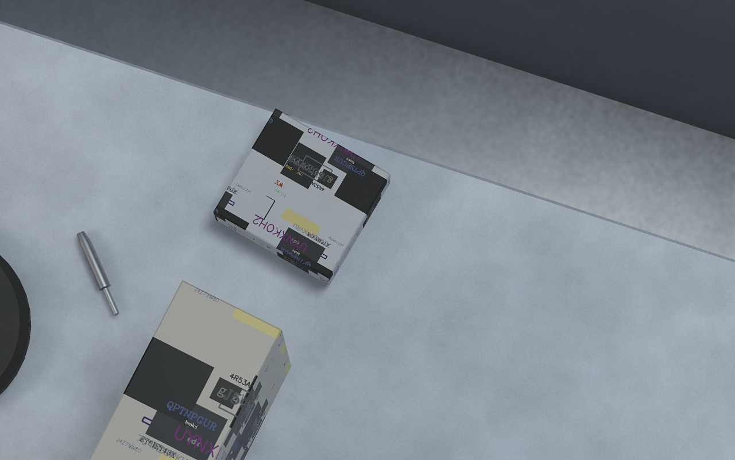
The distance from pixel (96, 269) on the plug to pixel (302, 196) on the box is 0.13 metres.
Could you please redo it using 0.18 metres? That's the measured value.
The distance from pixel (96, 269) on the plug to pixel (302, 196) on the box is 0.18 metres.
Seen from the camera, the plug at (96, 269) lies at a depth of 2.06 metres.
